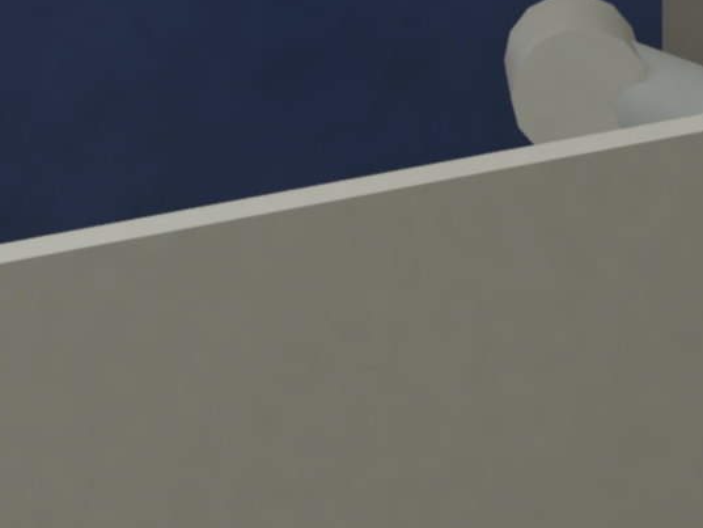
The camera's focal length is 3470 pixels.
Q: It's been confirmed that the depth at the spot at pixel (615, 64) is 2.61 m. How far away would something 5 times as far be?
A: 13.05 m
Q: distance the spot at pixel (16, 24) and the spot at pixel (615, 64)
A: 0.55 m
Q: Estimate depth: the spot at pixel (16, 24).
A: 2.88 m
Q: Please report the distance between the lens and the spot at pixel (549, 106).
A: 2.62 m
